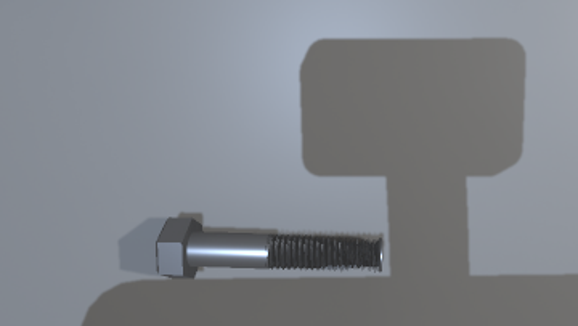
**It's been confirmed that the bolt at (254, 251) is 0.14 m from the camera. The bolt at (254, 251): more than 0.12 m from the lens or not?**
yes

